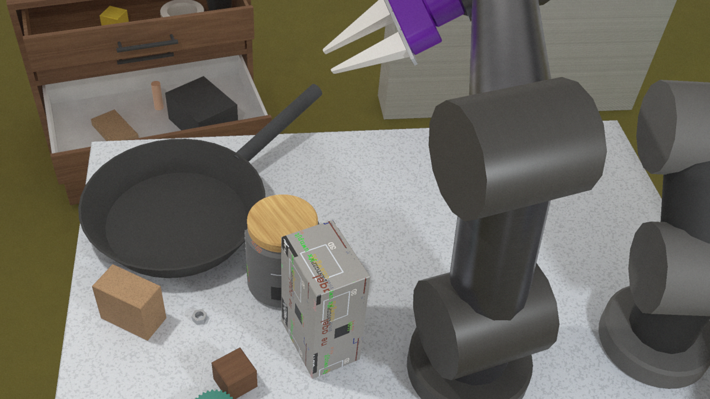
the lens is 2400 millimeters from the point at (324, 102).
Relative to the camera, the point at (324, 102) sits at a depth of 2400 millimeters.
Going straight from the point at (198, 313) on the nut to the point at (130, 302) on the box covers 89 millimeters.
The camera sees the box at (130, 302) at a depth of 811 millimeters.
